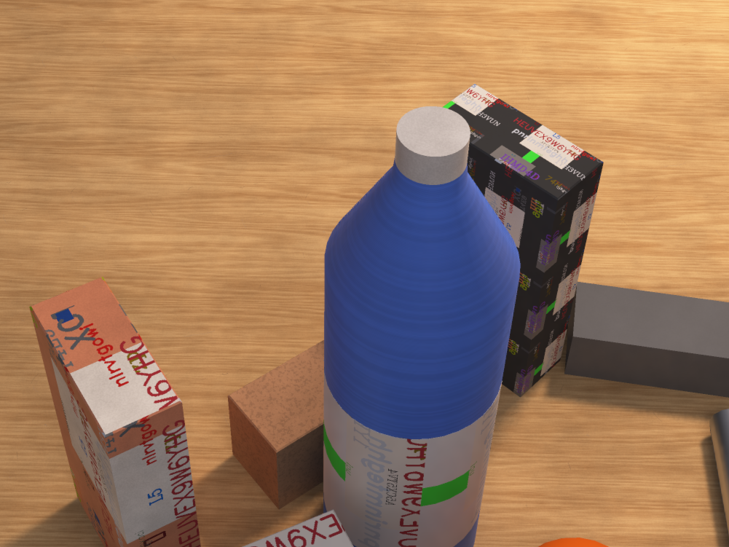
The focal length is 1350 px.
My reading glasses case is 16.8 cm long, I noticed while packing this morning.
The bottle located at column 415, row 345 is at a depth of 58.3 cm.
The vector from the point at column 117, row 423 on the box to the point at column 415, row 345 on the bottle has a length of 14.2 cm.
